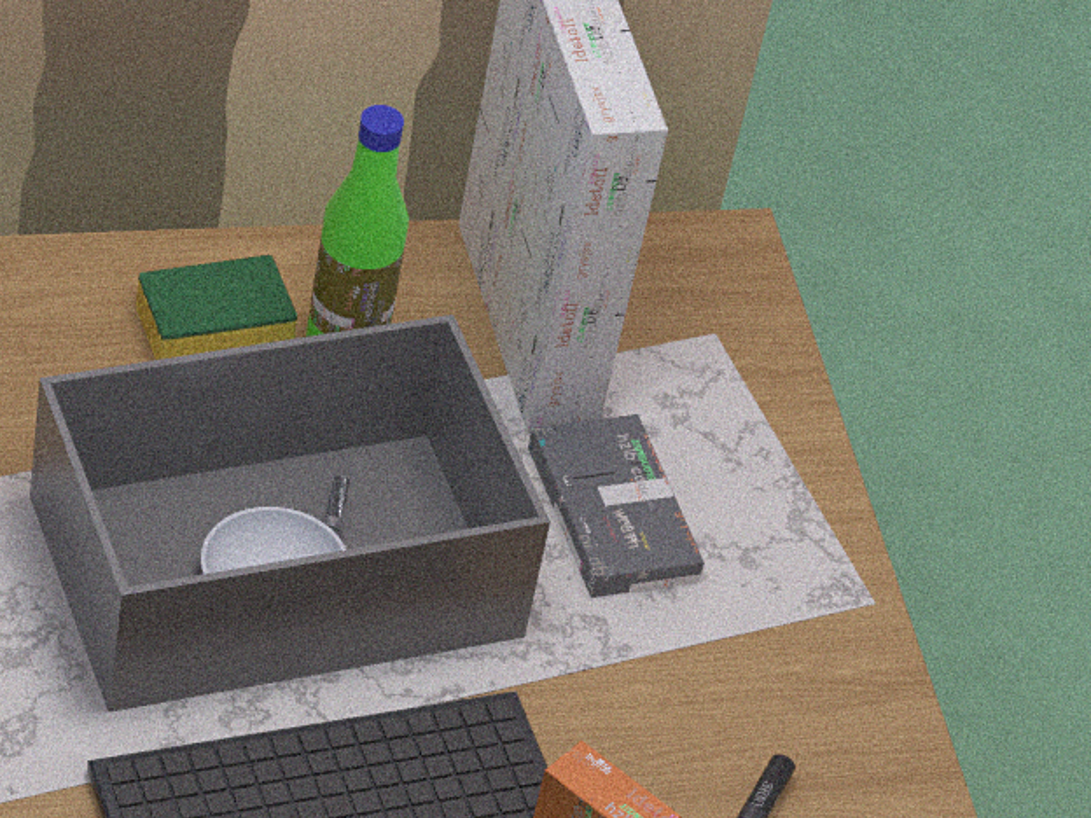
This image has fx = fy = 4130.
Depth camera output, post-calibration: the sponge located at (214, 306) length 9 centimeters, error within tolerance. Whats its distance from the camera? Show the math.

Physical size ≈ 9.0 cm, as given
Opposite edges: (140, 317), (287, 294)
Apparent size = √((287 - 140)² + (317 - 294)²) = 149 px
Depth = focal length × physical size / apparent size = 4130 × 9.0 / 149 = 249.5 cm
